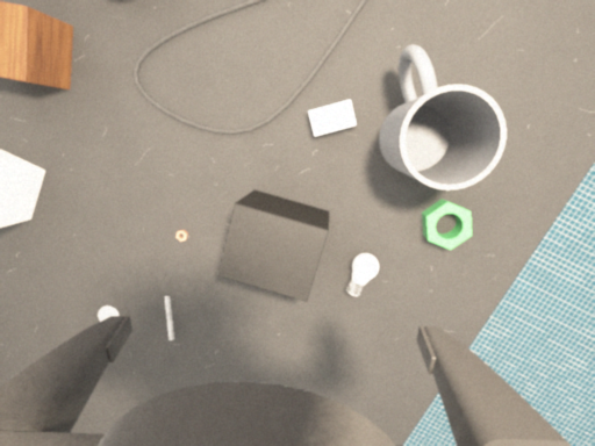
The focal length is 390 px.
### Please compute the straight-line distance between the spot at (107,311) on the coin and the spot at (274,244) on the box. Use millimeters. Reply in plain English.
Roughly 235 millimetres.

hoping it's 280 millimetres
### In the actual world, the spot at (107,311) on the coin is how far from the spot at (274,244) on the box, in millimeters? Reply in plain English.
About 235 millimetres apart.

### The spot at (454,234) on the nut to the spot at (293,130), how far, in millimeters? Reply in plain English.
About 179 millimetres apart.

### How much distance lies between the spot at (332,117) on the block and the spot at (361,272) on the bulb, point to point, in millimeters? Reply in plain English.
~144 millimetres

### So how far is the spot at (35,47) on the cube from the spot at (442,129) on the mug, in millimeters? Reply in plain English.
Approximately 355 millimetres.

